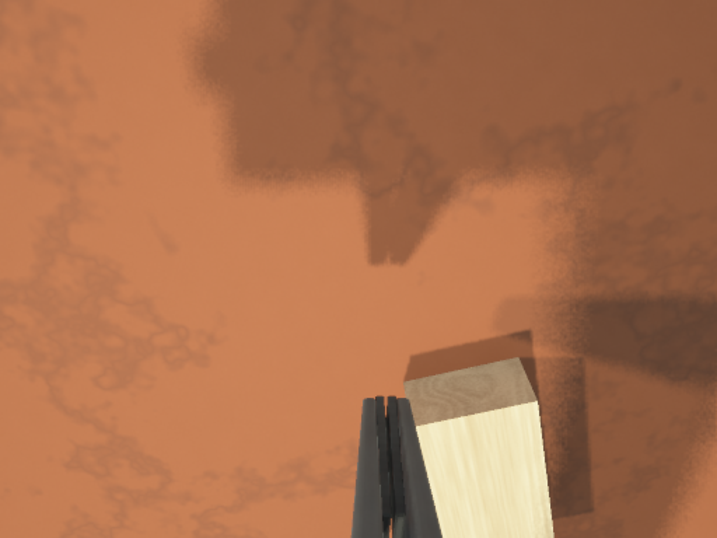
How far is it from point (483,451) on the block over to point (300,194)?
0.099 m

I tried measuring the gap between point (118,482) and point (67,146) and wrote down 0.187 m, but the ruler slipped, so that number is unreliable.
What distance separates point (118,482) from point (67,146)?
0.127 m

